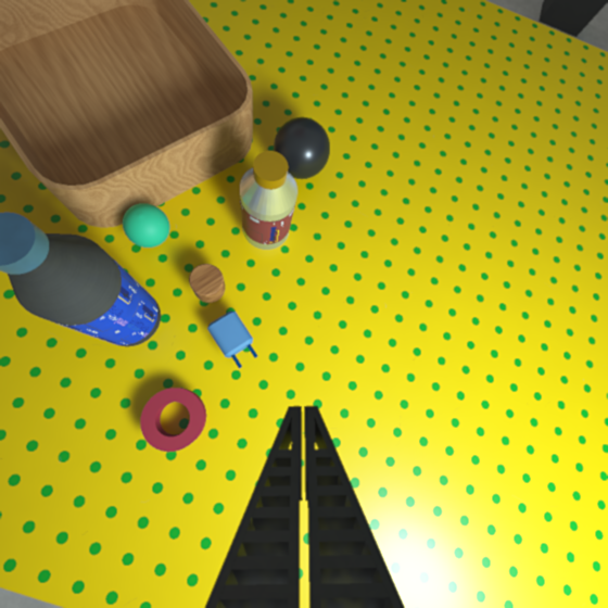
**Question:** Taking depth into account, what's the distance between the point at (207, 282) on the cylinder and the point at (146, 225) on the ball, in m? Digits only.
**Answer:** 0.083

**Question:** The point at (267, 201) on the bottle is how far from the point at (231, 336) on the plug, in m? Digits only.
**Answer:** 0.137

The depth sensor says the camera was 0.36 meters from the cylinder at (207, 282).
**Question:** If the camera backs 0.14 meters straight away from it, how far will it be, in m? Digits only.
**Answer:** 0.5

